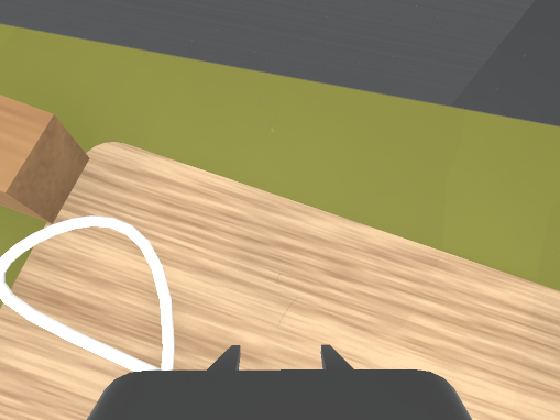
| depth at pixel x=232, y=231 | 18.2 centimetres |
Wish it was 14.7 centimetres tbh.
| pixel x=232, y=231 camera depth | 18.2 centimetres |
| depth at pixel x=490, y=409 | 16.6 centimetres |
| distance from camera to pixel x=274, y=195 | 18.8 centimetres |
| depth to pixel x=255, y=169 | 19.4 centimetres |
